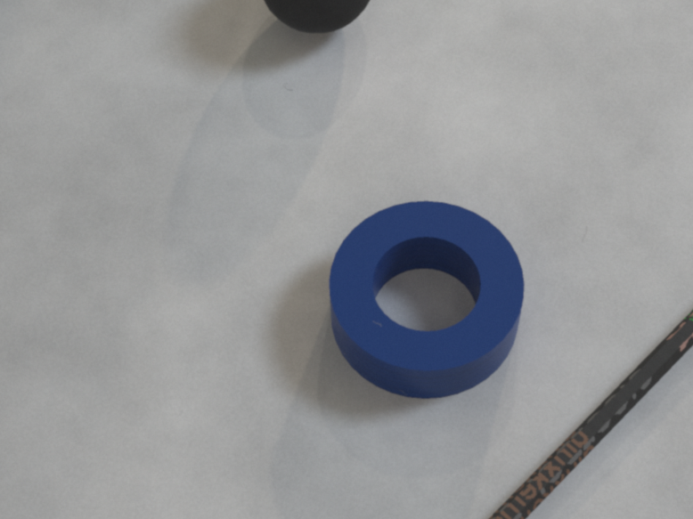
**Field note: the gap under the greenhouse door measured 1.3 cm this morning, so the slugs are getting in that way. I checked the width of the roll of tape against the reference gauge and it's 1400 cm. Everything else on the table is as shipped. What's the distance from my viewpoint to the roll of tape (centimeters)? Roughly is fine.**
43 cm

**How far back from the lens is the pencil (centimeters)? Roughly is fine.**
41 cm

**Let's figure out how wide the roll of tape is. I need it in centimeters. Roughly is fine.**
I think there's been a mix-up: it looks like 6 cm, not 1400 cm.

